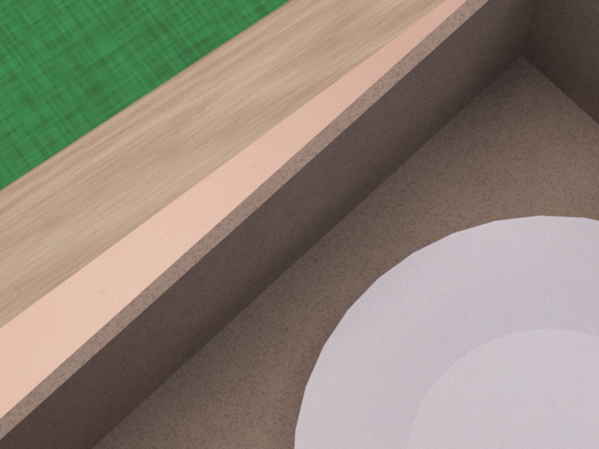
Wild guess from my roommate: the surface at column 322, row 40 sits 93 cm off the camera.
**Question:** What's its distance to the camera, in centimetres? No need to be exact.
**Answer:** 96 cm

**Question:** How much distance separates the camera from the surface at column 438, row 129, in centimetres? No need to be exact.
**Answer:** 93 cm

